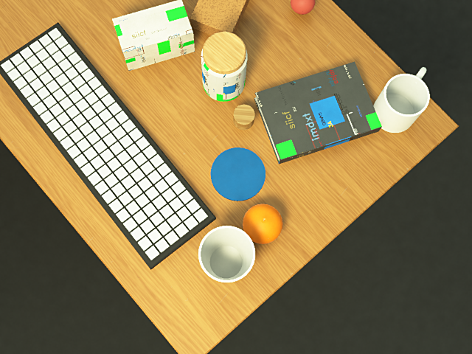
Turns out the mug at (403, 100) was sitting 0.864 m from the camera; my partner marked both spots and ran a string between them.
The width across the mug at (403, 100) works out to 0.068 m.
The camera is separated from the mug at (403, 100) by 0.864 m.
